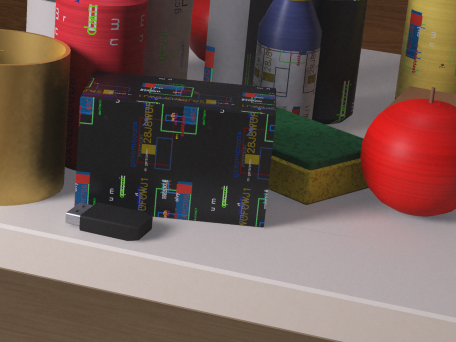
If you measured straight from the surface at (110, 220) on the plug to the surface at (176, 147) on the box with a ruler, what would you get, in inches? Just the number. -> 2.5
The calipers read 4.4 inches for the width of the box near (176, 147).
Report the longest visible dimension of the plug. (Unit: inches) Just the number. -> 1.9
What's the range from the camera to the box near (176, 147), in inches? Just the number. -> 29.6
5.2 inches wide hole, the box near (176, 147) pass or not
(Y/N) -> Y
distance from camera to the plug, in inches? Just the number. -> 28.7
